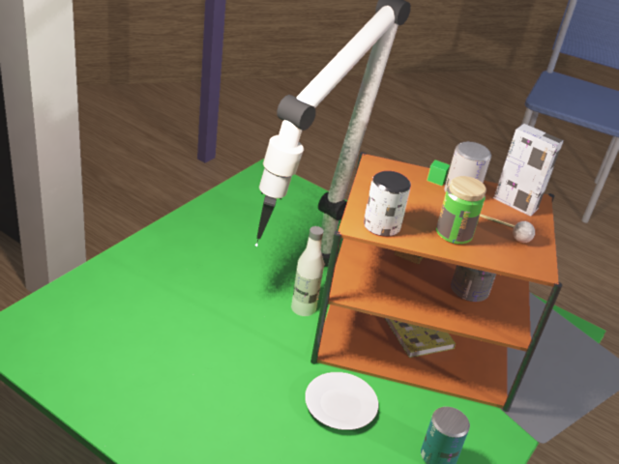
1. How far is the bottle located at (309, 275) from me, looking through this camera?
about 176 centimeters
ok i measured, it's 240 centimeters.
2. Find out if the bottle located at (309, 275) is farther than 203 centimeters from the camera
yep
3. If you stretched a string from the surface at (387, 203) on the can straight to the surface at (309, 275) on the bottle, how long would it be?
about 49 centimeters
